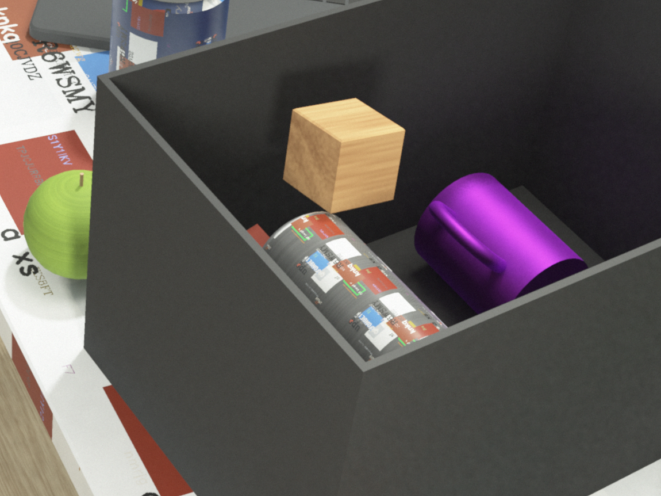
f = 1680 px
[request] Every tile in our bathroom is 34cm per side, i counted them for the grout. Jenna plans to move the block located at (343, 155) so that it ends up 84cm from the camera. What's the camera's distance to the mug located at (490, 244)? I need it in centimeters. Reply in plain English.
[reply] The camera is 111.8 centimeters from the mug located at (490, 244).
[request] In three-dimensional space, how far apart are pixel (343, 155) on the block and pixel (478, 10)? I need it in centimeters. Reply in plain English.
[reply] Close to 20.6 centimeters.
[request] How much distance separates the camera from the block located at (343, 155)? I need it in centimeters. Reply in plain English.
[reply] About 95.8 centimeters.
